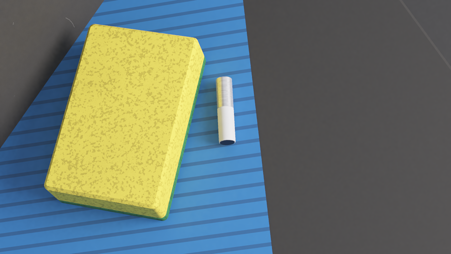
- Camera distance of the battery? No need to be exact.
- I'd say 65 cm.
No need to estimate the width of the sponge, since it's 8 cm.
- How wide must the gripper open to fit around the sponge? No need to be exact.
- 8 cm wide.
